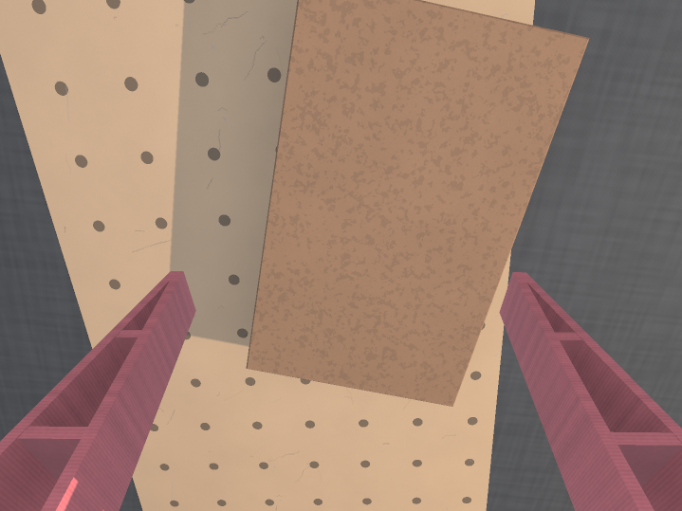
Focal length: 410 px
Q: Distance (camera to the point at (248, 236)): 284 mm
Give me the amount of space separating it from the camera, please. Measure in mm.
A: 284
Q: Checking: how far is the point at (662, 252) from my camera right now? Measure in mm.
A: 279
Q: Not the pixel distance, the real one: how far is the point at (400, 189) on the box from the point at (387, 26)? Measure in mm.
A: 83
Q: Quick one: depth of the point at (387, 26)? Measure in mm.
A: 204
